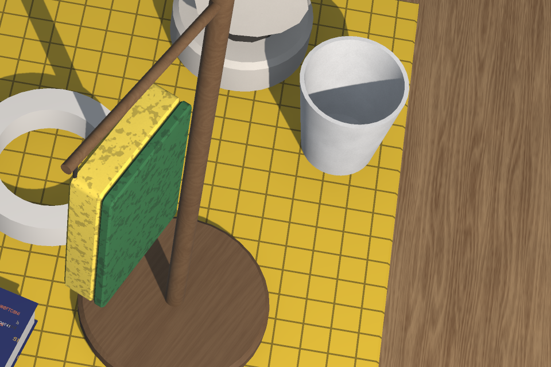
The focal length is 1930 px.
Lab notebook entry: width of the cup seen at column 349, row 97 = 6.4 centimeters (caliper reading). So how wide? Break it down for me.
Actual span = 6.4 cm (given)
Answer: 6.4 cm
